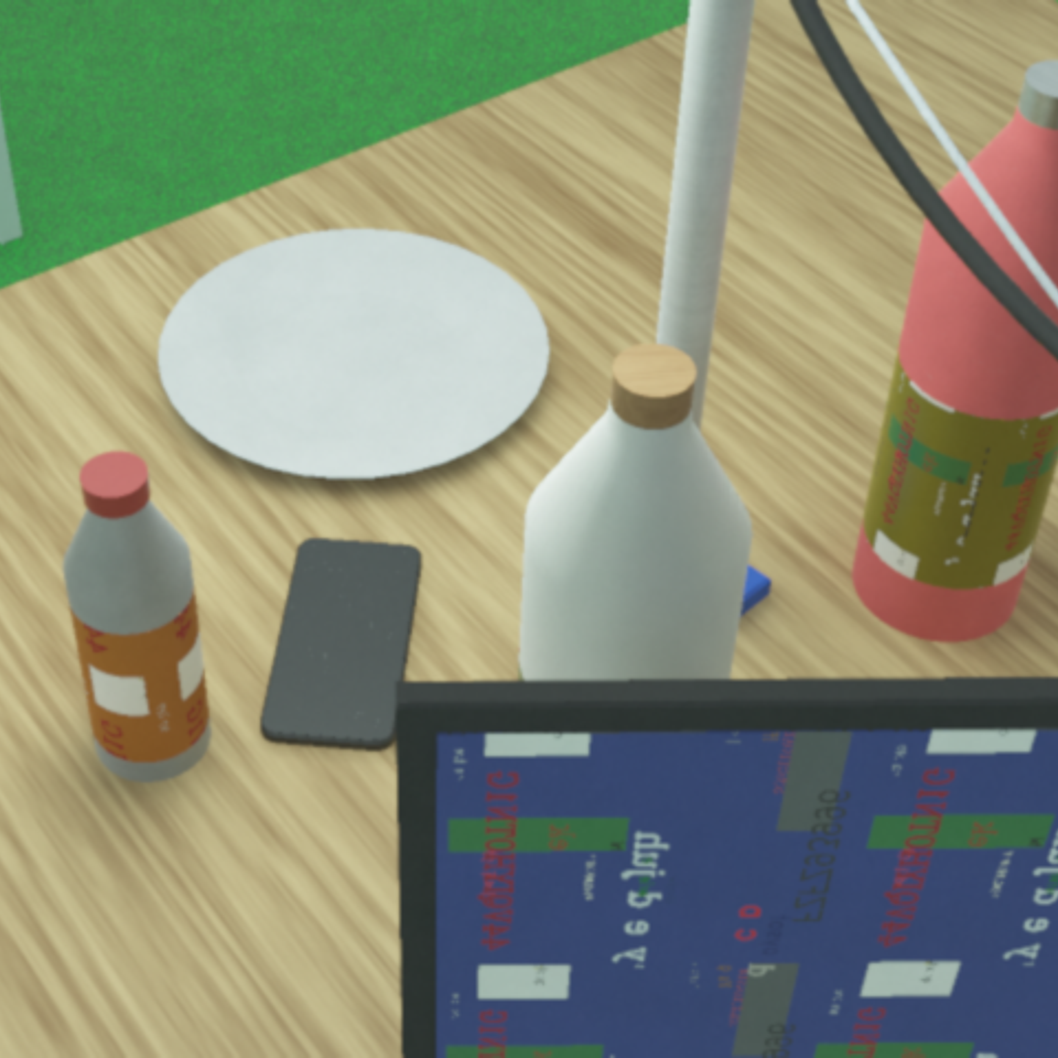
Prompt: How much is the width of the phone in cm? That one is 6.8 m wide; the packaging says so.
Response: 6.8 m can't be right. It looks like about 6.8 centimeters.

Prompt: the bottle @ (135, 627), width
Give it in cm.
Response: 5.6 centimeters

